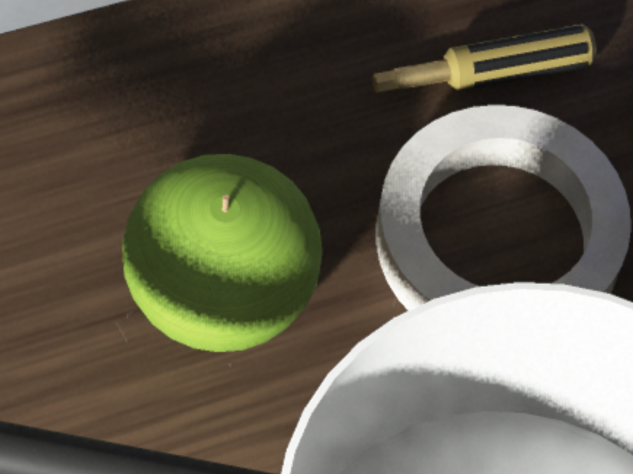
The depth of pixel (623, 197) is 1049mm.
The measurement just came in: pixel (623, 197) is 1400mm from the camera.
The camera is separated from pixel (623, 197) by 1400mm.
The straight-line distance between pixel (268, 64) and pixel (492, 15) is 145mm.
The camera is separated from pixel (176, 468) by 1164mm.
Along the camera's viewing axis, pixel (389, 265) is 1385mm out.
